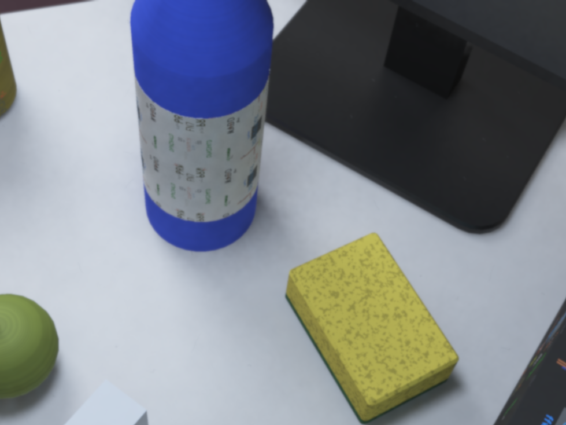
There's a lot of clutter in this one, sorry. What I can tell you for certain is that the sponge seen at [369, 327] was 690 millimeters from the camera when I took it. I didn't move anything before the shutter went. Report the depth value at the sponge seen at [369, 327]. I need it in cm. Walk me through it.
Depth ≈ 69.0 cm, as given
No estimate is needed, so the answer is 69.0 cm.
